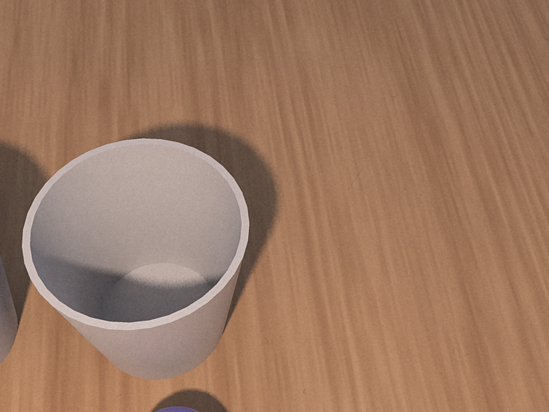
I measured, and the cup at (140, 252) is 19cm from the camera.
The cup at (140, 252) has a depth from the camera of 19cm.
